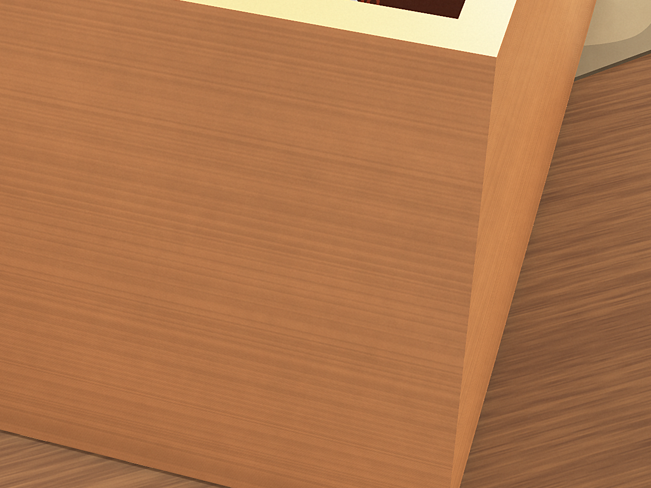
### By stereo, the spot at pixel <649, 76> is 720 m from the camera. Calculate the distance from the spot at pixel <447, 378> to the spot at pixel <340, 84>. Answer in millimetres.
They're about 117 mm apart.

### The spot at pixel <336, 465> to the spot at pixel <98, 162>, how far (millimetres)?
About 146 mm apart.

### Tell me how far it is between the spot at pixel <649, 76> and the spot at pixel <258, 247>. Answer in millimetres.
It comes to 340 mm.

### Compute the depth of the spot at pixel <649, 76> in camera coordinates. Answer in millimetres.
720 m can't be right. It looks like about 720 mm.

